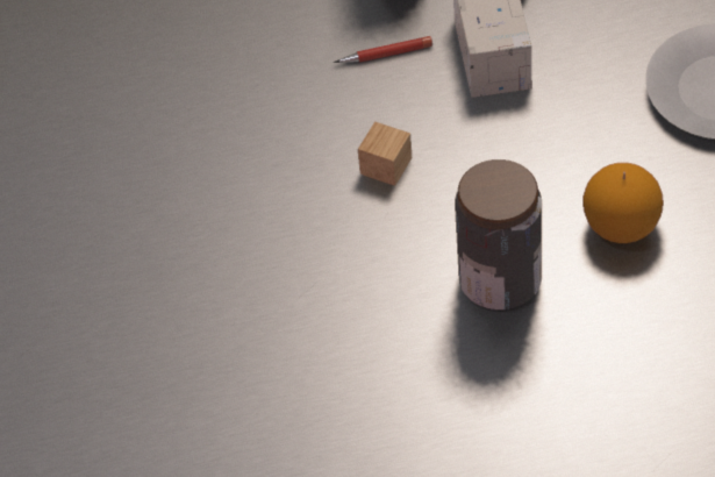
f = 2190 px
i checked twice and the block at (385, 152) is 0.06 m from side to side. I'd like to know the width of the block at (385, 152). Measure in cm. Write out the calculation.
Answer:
Physical span: about 6.0 cm (your figure)
So the width is 6.0 cm.
